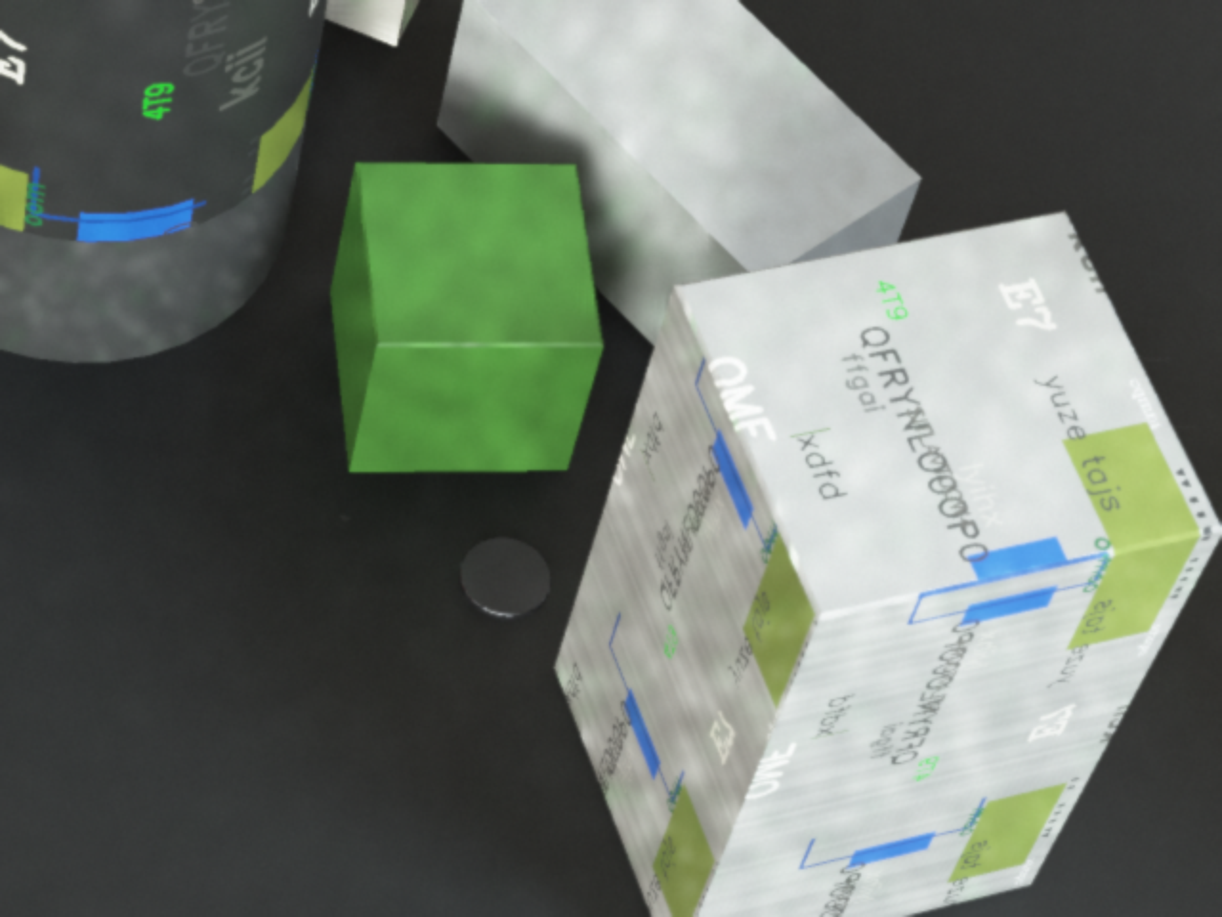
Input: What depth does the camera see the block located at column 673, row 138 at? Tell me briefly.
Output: I'd say 0.802m.
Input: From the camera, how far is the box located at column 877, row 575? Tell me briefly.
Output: About 0.651m from the camera.
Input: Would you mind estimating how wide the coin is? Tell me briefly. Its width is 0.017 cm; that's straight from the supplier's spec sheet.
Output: About 0.017m, going by the photo. Is 0.017 cm a typo?
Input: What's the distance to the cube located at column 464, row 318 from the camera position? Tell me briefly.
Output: The camera is 0.769m from the cube located at column 464, row 318.
